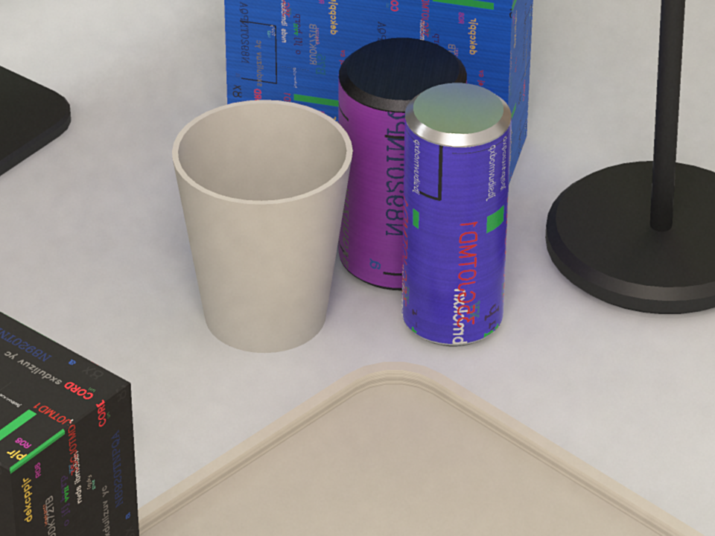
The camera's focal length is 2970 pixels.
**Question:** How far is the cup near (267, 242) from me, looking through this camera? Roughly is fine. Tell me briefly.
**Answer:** I'd estimate 5 ft.

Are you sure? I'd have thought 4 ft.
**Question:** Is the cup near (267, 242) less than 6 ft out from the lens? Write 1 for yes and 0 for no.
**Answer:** 1

